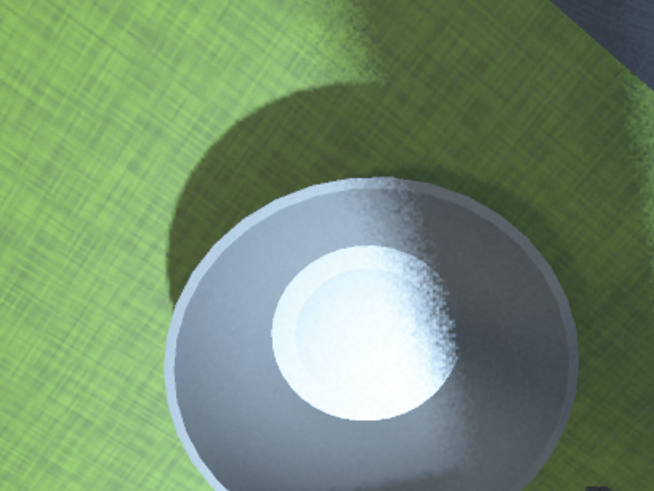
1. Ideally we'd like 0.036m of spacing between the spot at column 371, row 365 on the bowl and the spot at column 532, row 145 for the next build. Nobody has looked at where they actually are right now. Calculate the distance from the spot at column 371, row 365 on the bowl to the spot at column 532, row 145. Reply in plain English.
Estimated: 0.093m.
